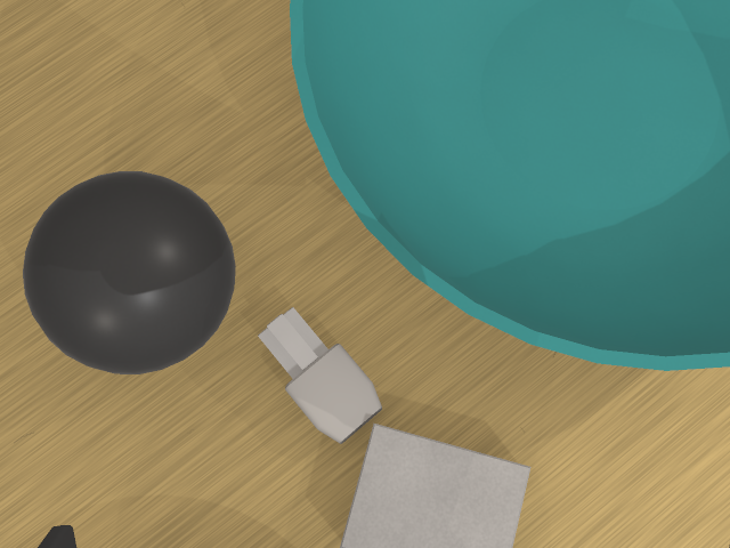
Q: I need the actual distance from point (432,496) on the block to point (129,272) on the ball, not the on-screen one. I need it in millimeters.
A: Approx. 87 millimeters
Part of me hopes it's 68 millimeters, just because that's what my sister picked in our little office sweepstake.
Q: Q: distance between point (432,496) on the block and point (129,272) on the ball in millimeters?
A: Approx. 87 millimeters
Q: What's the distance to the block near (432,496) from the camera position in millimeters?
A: Approx. 196 millimeters
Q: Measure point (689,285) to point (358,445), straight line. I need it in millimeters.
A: Approx. 93 millimeters
